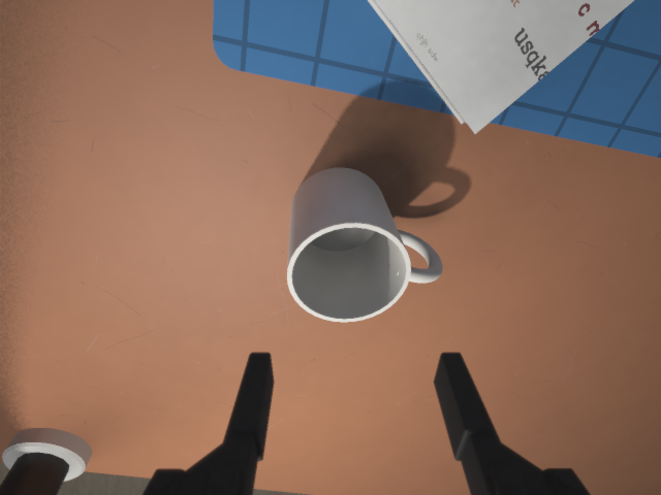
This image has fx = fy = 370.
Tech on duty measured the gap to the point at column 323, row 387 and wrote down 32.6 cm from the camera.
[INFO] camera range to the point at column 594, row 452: 42.2 cm
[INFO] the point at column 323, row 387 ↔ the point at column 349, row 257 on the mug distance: 14.9 cm
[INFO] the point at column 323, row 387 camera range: 32.6 cm
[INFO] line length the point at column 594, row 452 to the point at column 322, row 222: 47 cm
